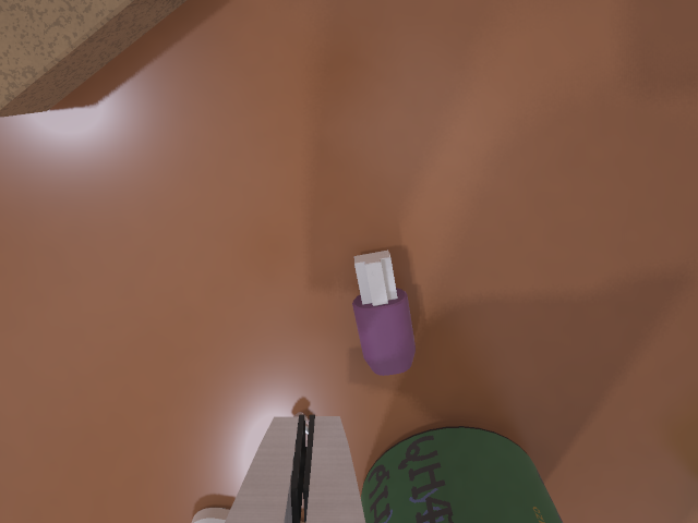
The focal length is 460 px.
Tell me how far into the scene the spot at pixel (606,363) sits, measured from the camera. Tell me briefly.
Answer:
Depth: 0.174 m.
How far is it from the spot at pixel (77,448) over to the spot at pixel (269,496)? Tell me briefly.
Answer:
Just about 0.122 m.
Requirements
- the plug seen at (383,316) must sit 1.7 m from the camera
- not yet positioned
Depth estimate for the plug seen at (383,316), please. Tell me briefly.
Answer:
0.149 m.
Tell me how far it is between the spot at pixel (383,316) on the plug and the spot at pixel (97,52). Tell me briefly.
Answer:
~0.109 m
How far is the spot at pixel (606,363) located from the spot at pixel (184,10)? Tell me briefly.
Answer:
0.184 m or so.
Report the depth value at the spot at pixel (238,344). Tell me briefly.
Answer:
Depth: 0.169 m.
